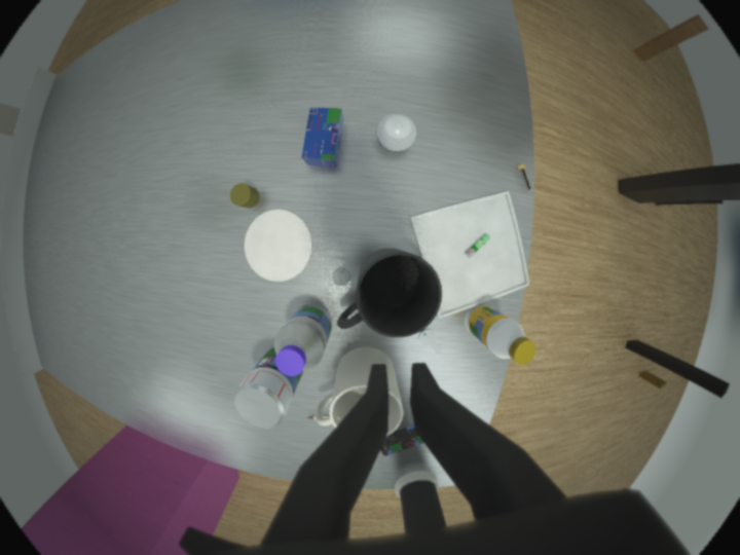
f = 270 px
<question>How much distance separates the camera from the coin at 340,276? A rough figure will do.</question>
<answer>Its depth is about 37 centimeters.</answer>
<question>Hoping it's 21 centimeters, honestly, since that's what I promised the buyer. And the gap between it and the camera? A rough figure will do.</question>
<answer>Close to 37 centimeters.</answer>
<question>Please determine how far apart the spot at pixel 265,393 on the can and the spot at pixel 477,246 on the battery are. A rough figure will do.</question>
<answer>Around 33 centimeters, point to point.</answer>
